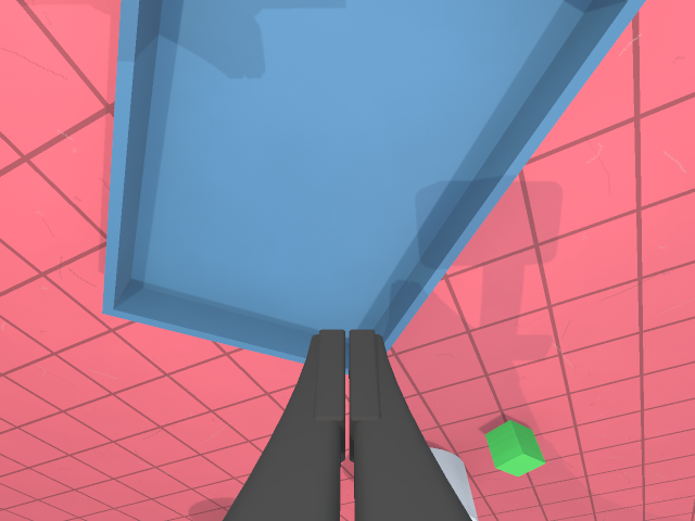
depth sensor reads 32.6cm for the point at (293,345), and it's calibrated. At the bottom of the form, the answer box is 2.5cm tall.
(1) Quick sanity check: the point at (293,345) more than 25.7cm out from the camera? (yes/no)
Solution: Yes
